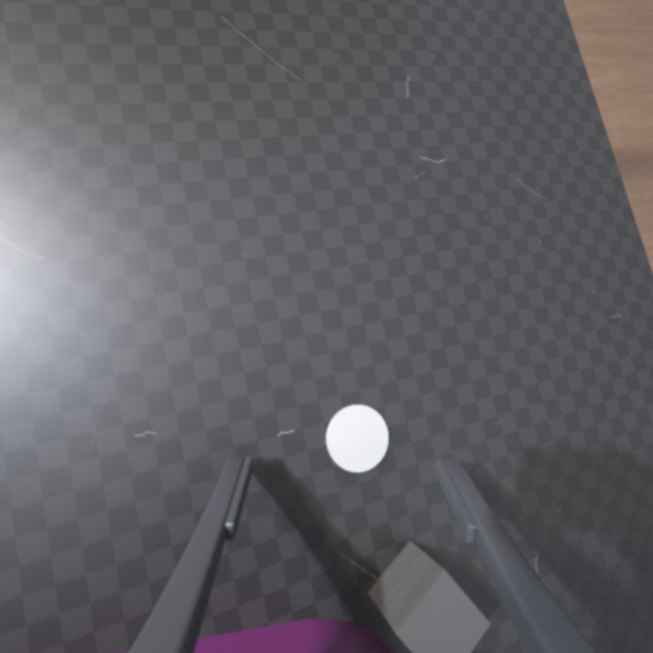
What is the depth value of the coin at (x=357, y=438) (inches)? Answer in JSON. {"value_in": 5.9}
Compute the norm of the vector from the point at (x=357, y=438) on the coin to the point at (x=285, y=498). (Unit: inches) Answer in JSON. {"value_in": 1.4}
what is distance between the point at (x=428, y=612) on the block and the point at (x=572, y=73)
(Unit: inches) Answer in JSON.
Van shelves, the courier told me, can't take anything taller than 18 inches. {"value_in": 11}
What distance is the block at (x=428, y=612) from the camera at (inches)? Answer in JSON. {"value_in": 4.9}
